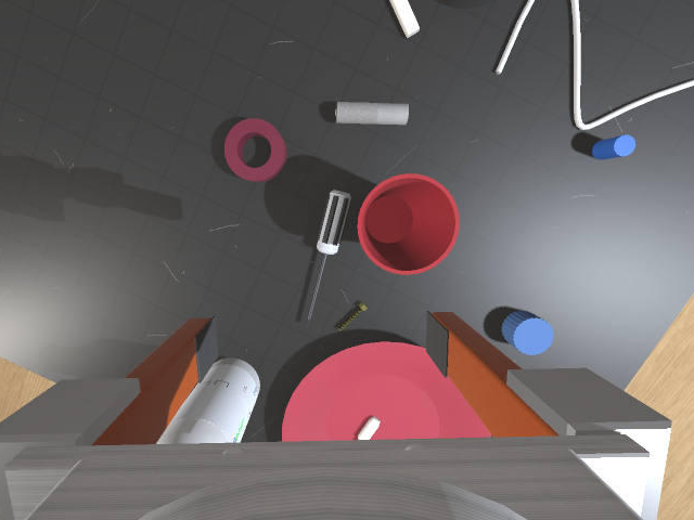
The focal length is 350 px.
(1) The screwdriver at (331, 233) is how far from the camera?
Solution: 12.9 inches
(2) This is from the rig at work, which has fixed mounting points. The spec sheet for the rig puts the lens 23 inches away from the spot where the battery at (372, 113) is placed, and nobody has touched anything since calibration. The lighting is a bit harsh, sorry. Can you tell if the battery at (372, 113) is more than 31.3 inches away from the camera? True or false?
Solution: False
